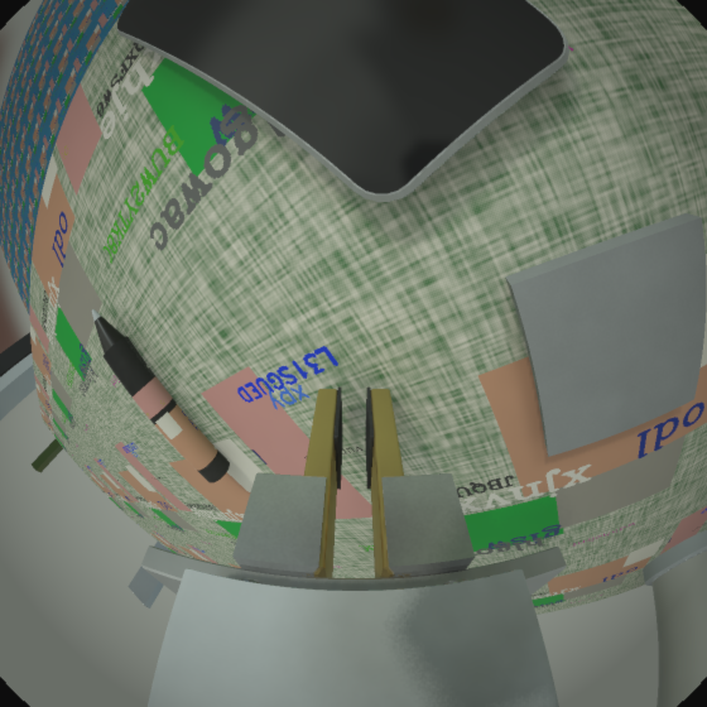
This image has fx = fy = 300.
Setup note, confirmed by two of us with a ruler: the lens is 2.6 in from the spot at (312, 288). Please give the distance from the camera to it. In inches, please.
2.6 in.
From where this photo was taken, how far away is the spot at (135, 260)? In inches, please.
3 in.
